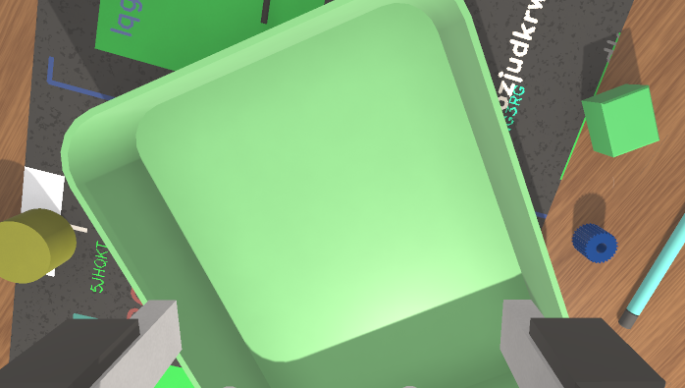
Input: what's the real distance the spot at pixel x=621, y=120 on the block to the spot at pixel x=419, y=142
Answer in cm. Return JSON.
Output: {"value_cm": 12.3}
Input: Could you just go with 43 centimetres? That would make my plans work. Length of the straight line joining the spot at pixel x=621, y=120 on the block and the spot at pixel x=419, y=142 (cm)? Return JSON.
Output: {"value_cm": 12.3}
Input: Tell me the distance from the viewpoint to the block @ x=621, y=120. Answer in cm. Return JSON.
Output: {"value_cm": 26.1}
